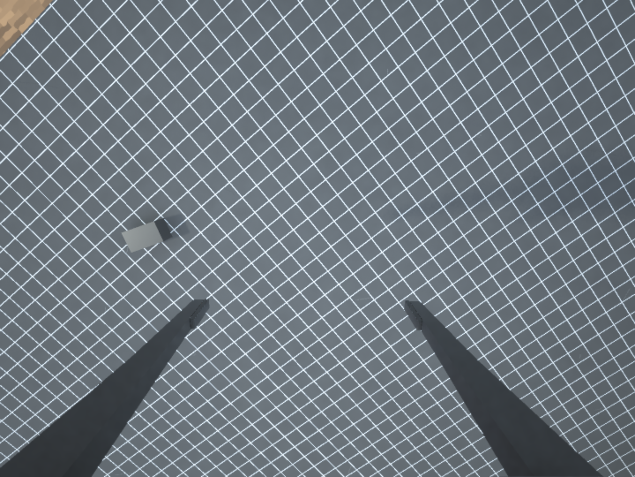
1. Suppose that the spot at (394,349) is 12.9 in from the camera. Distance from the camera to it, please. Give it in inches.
12.9
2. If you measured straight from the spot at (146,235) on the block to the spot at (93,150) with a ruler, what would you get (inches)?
3.6
